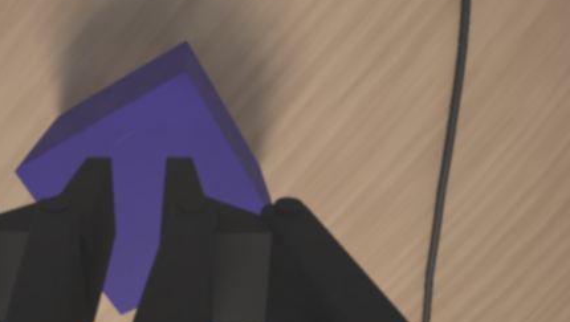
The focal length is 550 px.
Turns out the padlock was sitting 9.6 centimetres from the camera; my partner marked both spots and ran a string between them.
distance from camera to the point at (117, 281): 16.3 centimetres
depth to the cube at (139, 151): 14.9 centimetres
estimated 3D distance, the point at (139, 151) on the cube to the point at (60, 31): 7.3 centimetres
